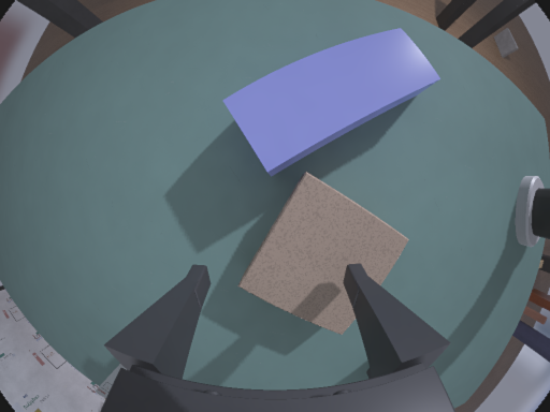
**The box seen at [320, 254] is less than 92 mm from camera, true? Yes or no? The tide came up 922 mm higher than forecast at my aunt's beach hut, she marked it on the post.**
No.

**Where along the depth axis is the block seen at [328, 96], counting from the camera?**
About 94 mm.

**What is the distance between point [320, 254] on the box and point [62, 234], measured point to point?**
About 268 mm.

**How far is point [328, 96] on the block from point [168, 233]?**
About 137 mm.

